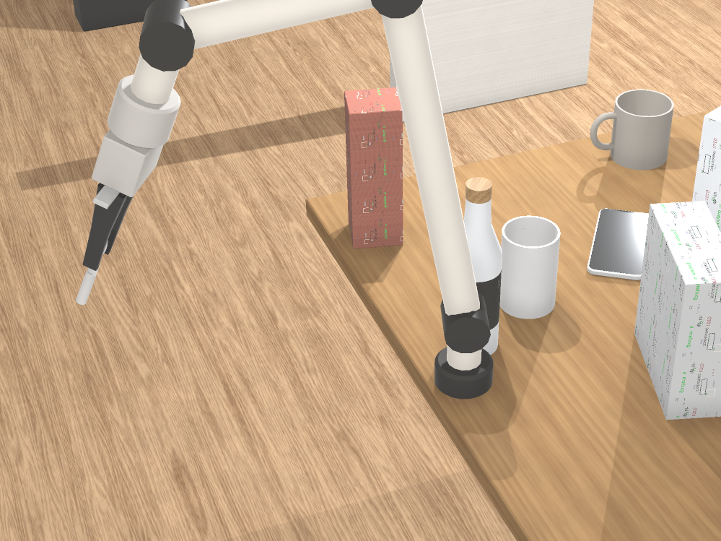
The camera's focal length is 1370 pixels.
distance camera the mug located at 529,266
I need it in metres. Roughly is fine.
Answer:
~1.7 m
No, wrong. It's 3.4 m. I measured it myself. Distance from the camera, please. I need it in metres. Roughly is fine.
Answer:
3.4 m
